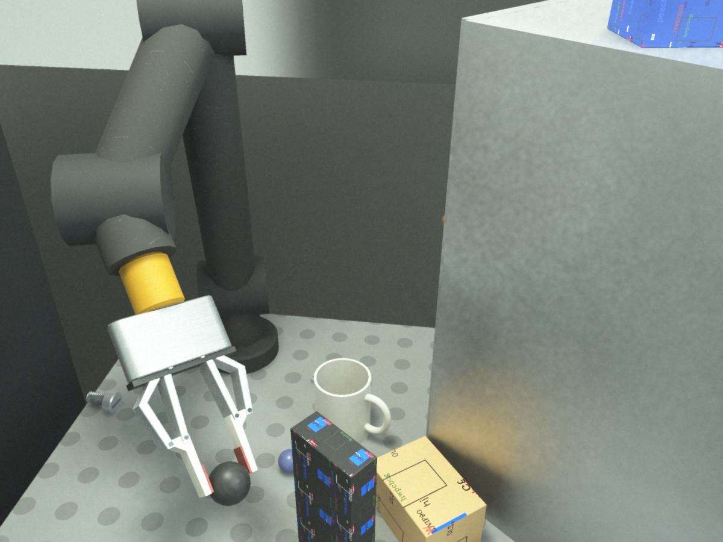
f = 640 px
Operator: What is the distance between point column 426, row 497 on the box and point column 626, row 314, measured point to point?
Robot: 32.3 centimetres
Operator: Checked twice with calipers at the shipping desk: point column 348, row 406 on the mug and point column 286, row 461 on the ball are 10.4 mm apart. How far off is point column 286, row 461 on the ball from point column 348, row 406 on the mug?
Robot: It looks closer to 10.4 centimetres, so I'd double-check that 10.4 mm.
